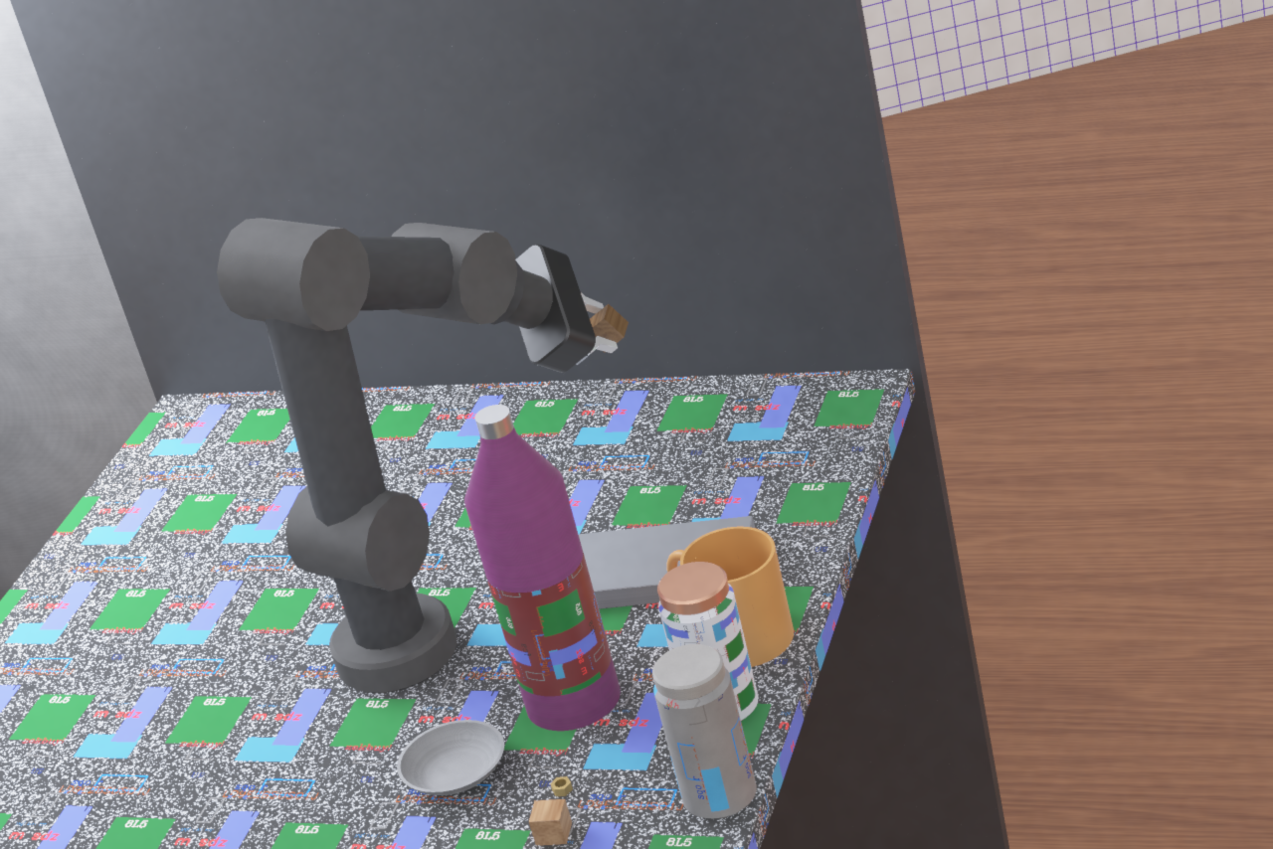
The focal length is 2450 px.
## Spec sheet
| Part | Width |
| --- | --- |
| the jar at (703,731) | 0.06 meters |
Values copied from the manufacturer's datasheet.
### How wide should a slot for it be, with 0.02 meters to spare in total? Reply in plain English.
That comes to 0.08 meters.

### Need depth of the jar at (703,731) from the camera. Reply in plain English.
It's 1.93 meters away.

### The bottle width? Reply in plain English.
0.08 meters

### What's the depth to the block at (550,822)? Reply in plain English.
The camera is 1.99 meters from the block at (550,822).

